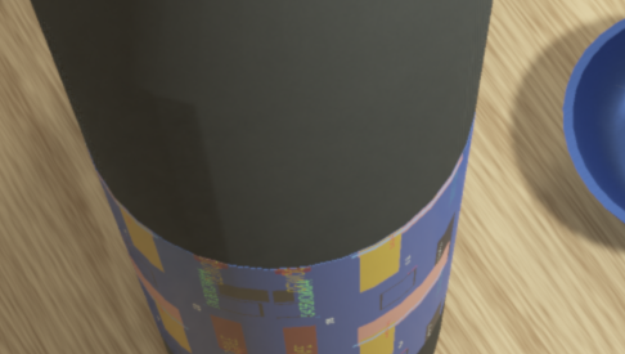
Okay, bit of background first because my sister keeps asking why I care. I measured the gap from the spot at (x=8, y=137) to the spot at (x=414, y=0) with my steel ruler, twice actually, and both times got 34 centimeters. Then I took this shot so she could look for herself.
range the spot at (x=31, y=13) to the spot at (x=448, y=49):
34.6 centimeters.
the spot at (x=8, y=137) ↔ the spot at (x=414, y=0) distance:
34 centimeters.
